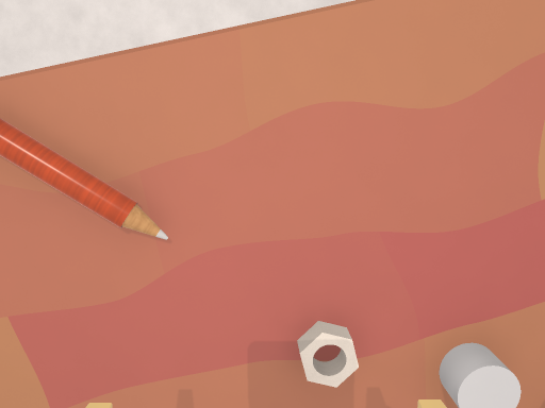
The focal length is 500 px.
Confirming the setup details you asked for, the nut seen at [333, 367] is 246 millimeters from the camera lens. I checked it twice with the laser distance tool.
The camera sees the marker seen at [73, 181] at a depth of 216 millimeters.
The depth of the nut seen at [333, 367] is 246 millimeters.
